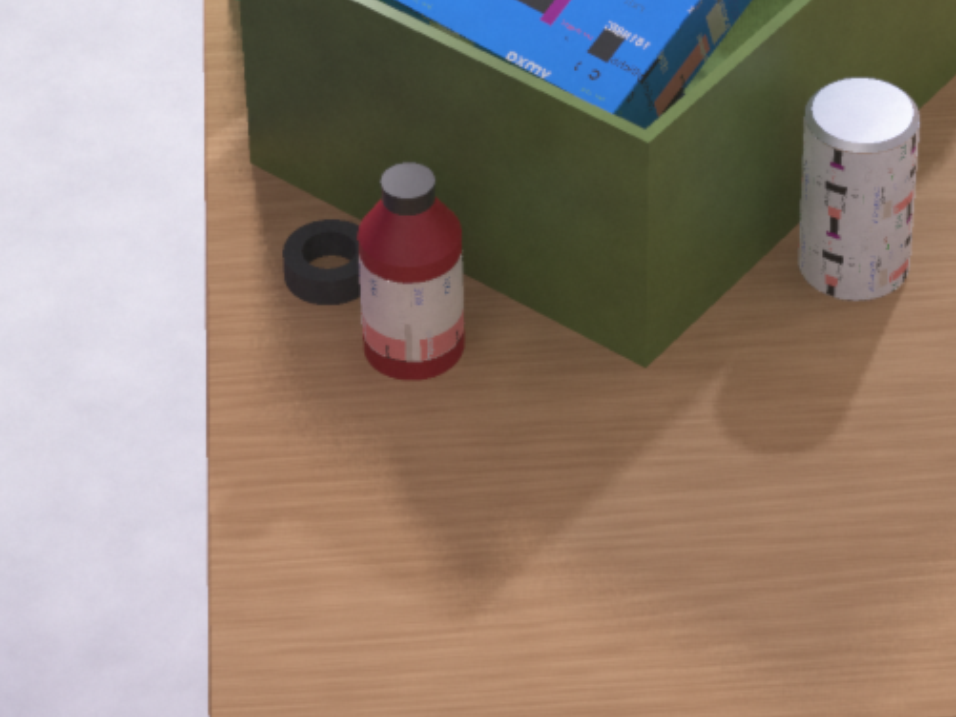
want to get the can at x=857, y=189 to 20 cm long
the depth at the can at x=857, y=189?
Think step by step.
True size ≈ 13.3 cm
Edge pixels: (854, 300), (863, 79)
Size in pixels = √((863 - 854)² + (300 - 79)²) = 221 px
Focal length ≈ 3800 px
Distance = focal length · true size / size in pixels = 3800 · 13.3 / 221 = 228.7 cm
